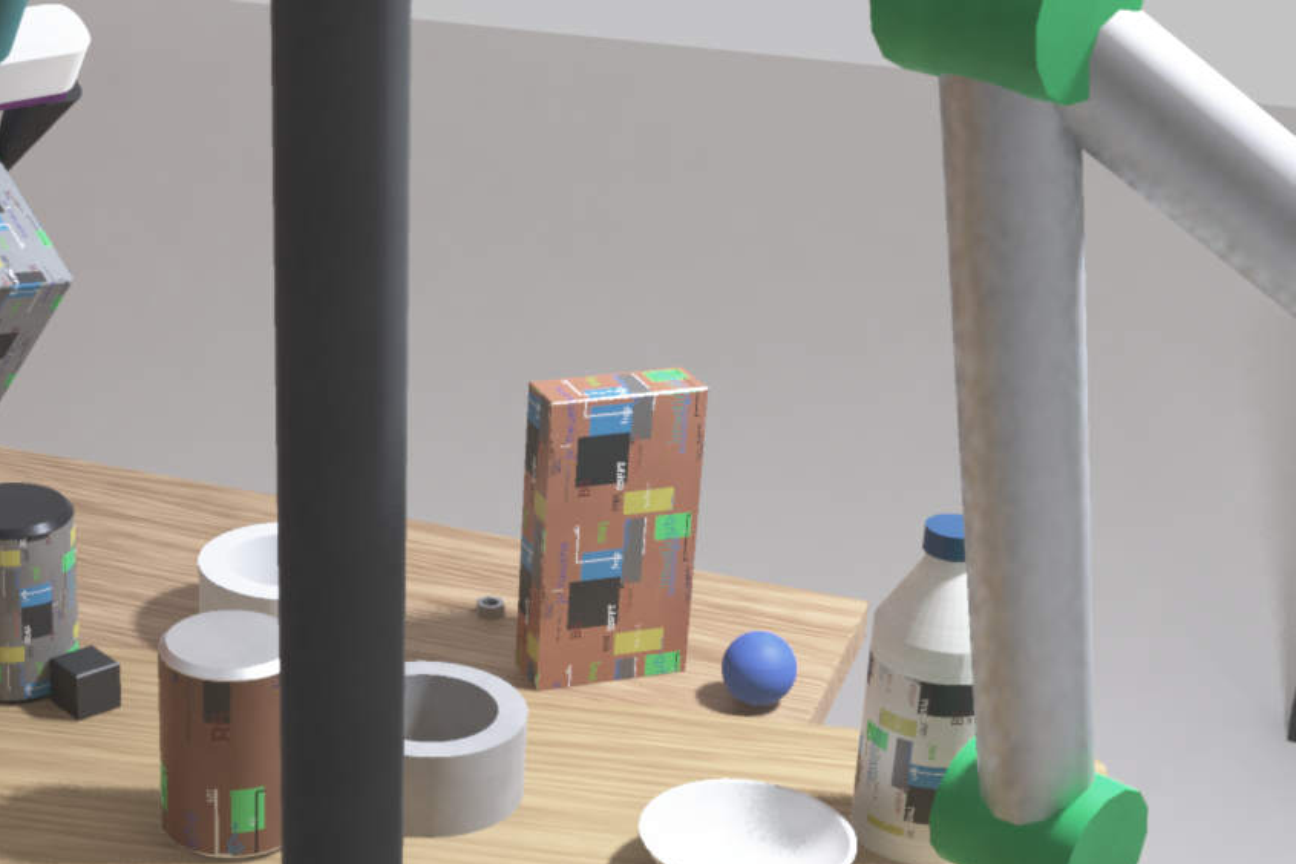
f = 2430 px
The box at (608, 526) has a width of 0.1 m.
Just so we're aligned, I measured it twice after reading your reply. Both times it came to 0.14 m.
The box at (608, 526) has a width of 0.14 m.
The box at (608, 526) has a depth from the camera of 1.9 m.
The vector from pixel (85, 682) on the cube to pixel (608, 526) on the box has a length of 0.43 m.
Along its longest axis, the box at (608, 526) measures 0.25 m.
